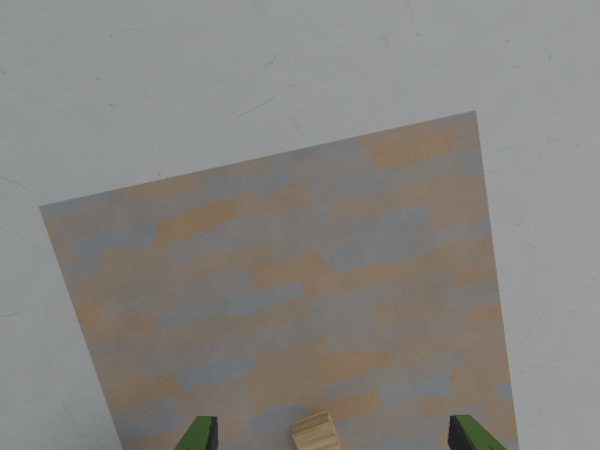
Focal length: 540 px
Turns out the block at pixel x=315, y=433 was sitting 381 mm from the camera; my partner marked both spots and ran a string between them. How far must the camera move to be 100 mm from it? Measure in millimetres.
281 mm

